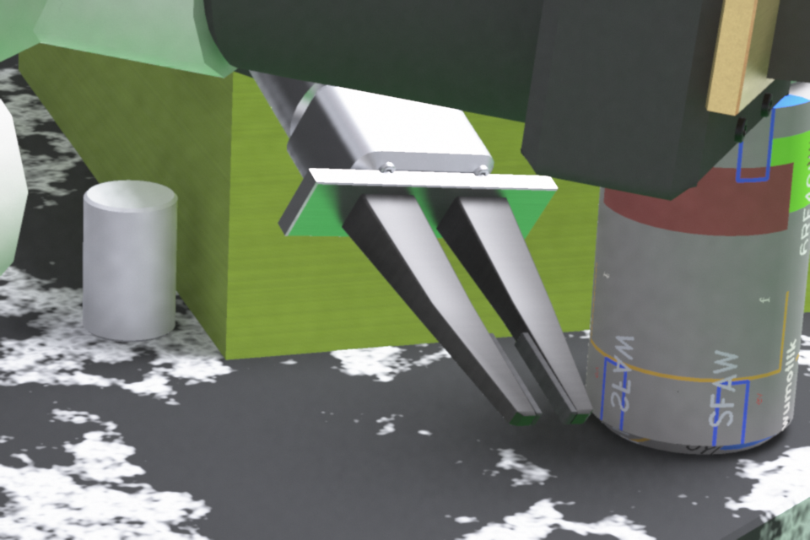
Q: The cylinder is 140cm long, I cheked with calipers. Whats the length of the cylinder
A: That 140cm doesn't fit this picture. I'd estimate 6.4cm.
